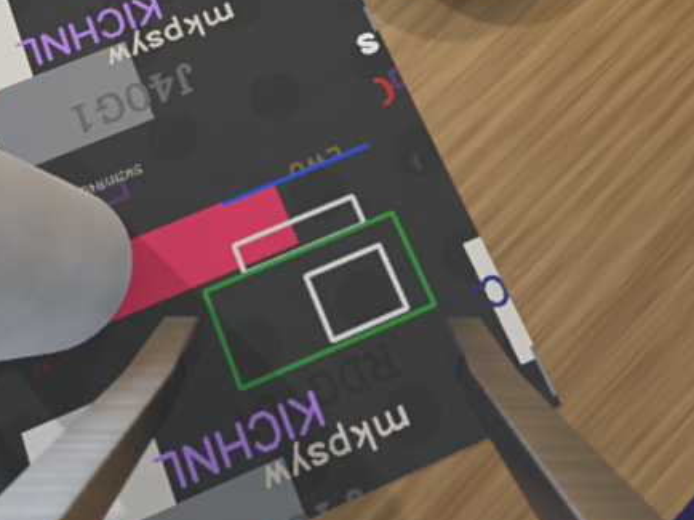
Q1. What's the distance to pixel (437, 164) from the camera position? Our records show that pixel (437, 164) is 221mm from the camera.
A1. 221mm.

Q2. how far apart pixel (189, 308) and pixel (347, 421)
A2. 92mm.

